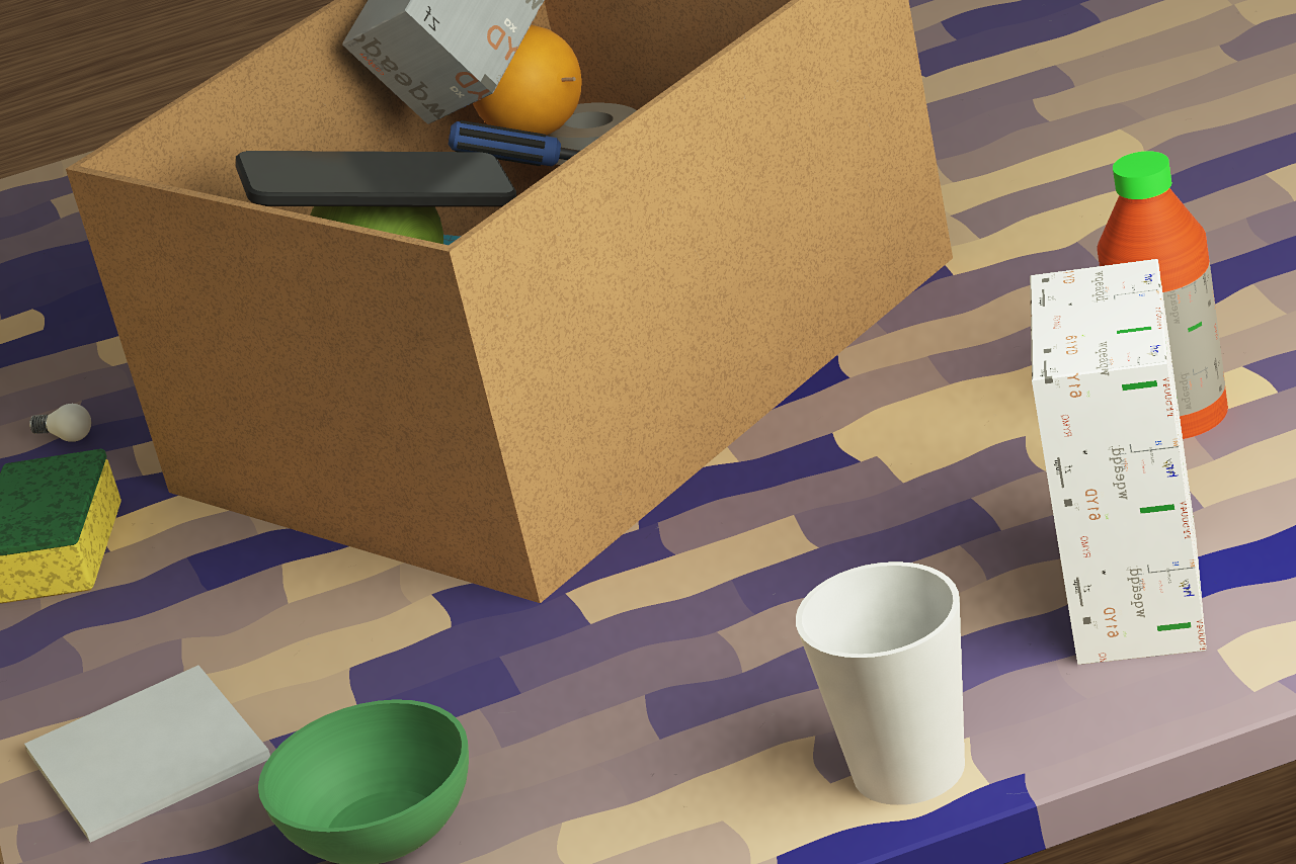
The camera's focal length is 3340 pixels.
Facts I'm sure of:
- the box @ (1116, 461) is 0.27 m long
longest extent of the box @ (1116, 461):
0.27 m
